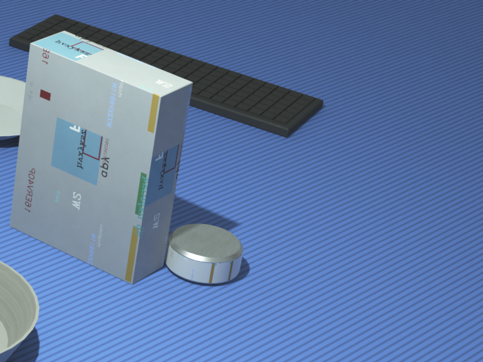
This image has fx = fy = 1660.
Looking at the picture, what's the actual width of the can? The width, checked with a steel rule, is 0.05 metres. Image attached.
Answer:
0.05 metres.
